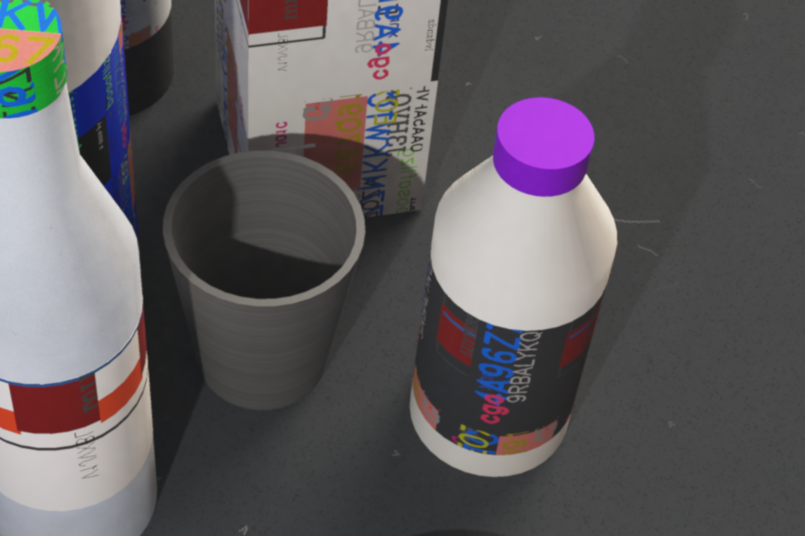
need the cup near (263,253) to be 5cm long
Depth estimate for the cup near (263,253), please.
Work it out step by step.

Physical size ≈ 9.5 cm
Endpoints: (242, 152), (309, 392)
Apparent size = √((309 − 242)² + (392 − 152)²) = 249 px
Focal length ≈ 1700 px
Distance = focal length × physical size / apparent size = 1700 × 9.5 / 249 = 64.9 cm
